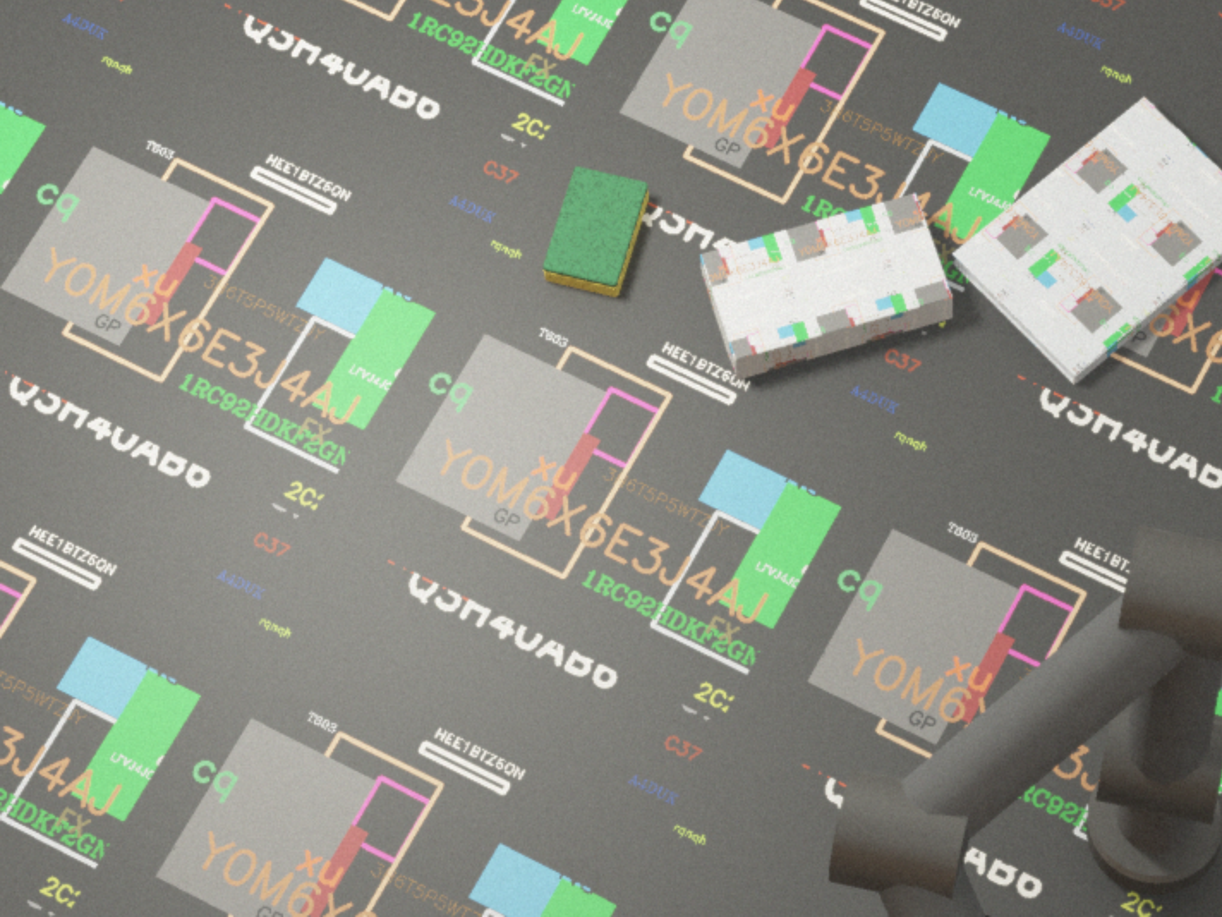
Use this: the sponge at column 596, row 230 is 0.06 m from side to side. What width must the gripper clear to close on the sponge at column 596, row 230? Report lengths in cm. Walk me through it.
True size ≈ 6.0 cm (given)
There's nothing to calculate: the width is 6.0 cm.
